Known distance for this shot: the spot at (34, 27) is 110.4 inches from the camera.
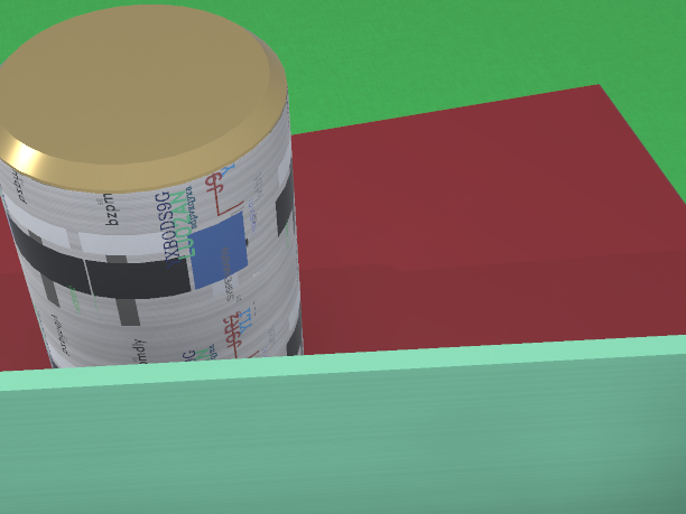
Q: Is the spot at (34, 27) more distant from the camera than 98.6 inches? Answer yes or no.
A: Yes
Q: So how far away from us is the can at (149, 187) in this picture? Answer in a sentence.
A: That's 12.5 inches.
